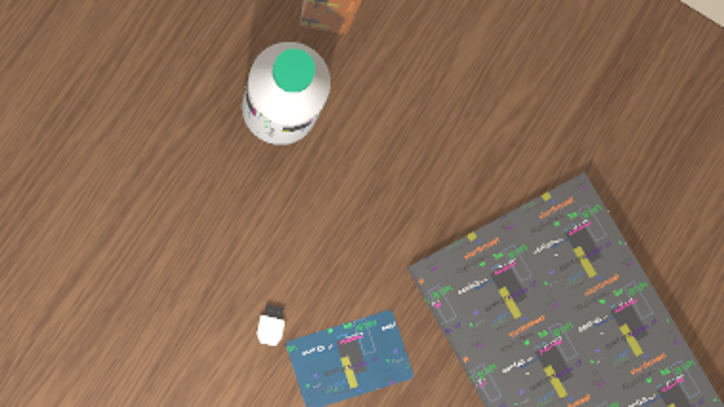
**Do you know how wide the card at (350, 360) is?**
0.05 m

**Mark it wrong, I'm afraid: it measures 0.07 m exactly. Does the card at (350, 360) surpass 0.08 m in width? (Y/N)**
N

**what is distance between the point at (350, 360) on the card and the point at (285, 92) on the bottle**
0.29 m

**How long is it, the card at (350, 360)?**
0.11 m

